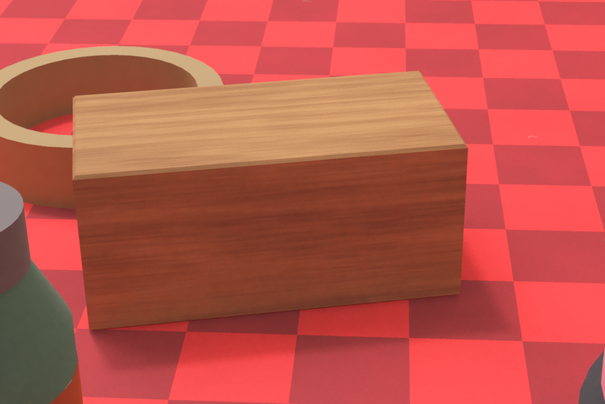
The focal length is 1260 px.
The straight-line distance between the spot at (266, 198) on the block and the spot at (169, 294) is 4.2 centimeters.
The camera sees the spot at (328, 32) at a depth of 59.5 centimeters.
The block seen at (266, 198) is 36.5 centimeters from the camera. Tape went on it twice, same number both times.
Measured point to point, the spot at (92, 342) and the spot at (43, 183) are 9 centimeters apart.
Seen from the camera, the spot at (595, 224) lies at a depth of 43.1 centimeters.
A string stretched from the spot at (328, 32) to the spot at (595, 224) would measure 20.6 centimeters.
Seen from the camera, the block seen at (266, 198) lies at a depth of 36.5 centimeters.
